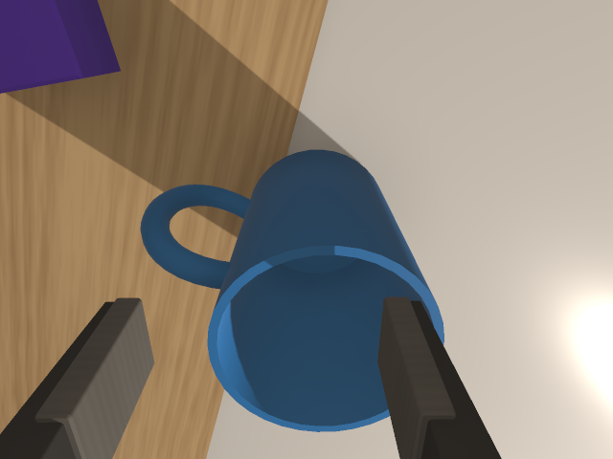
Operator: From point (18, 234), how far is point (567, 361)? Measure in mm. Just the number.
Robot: 350
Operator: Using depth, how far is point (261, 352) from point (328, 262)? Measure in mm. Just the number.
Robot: 83
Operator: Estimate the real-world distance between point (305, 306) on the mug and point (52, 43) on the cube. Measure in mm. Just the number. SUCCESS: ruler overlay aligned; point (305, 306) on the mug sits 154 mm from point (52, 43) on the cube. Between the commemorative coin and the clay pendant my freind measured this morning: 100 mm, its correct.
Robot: 154
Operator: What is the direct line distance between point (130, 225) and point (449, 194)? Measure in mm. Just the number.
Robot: 177
